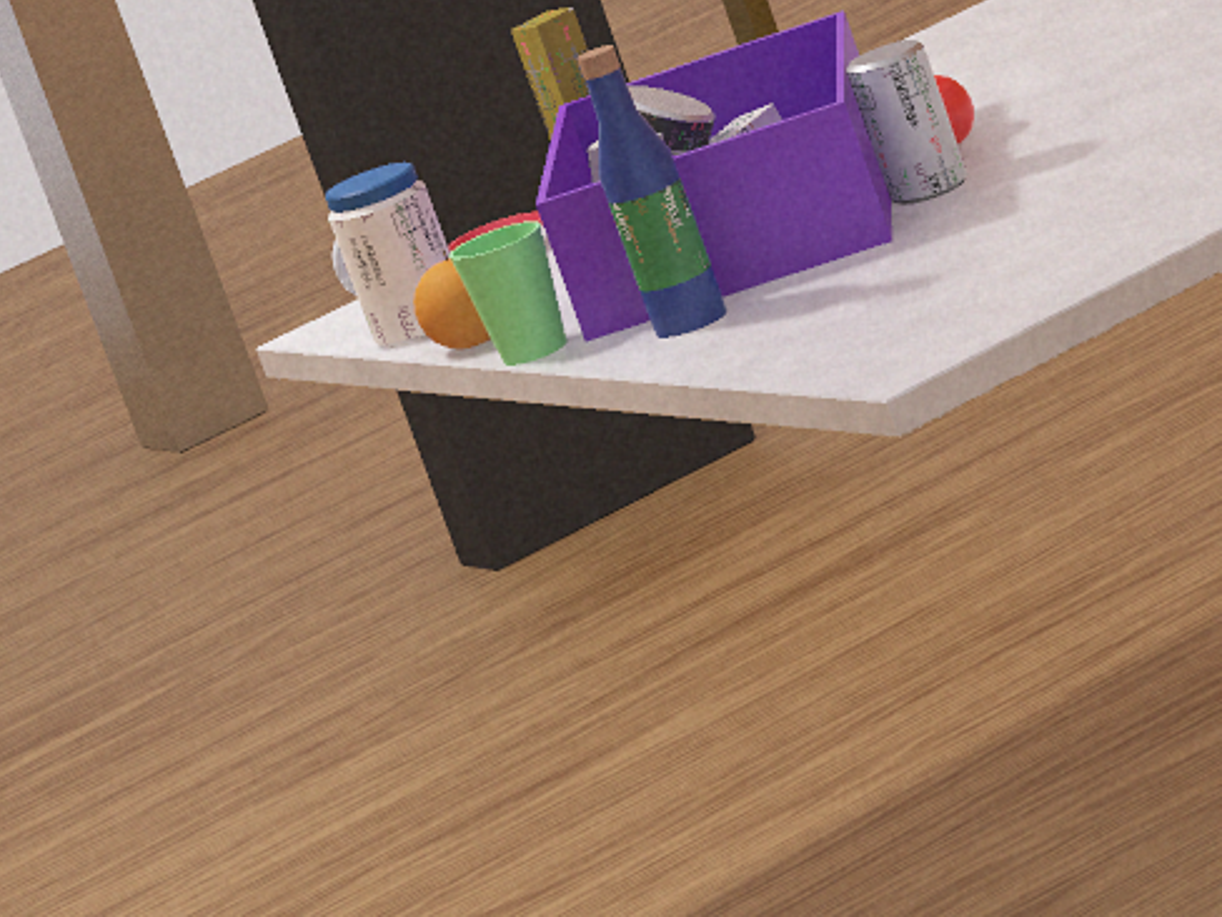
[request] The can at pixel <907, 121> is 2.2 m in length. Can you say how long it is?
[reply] That 2.2 m doesn't fit this picture. I'd estimate 0.13 m.
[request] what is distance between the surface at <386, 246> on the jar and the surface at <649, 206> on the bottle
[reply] 0.37 m.
